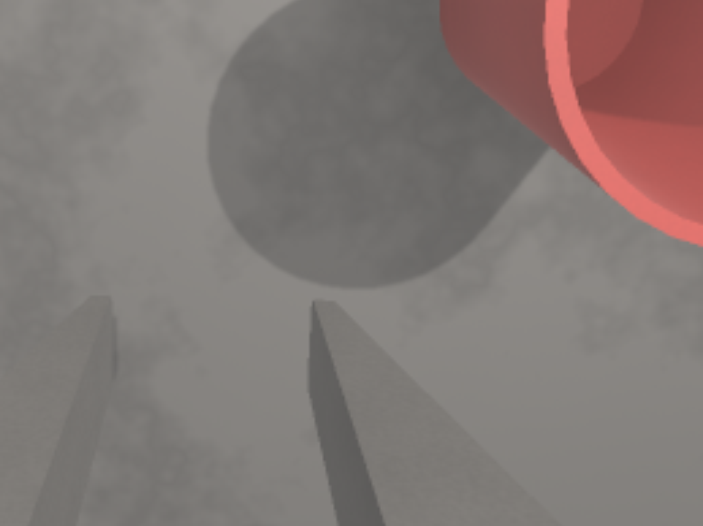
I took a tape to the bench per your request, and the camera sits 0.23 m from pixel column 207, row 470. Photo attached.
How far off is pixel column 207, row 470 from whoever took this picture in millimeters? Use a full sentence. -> The depth of pixel column 207, row 470 is 230 mm.
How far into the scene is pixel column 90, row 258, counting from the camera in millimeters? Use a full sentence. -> The distance between the lens and pixel column 90, row 258 is 199 mm.
